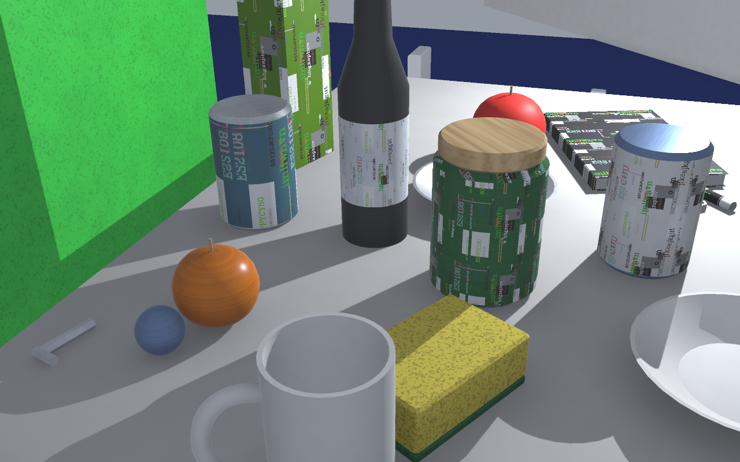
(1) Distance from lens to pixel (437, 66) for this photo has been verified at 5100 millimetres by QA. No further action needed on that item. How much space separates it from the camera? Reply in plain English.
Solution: It's 5100 millimetres away.
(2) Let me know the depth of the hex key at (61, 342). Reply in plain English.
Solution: It's 629 millimetres away.
